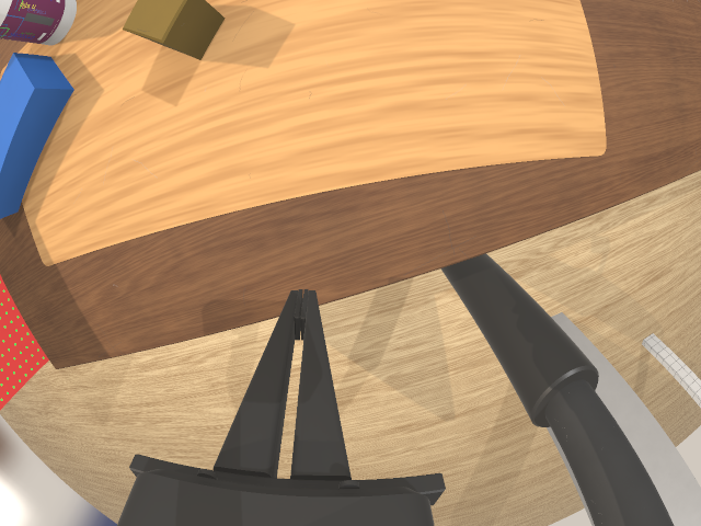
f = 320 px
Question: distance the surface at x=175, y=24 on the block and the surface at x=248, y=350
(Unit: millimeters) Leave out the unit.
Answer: 1176

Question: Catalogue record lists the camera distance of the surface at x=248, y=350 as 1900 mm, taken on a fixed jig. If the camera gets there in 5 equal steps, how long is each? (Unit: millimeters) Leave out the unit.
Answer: 380

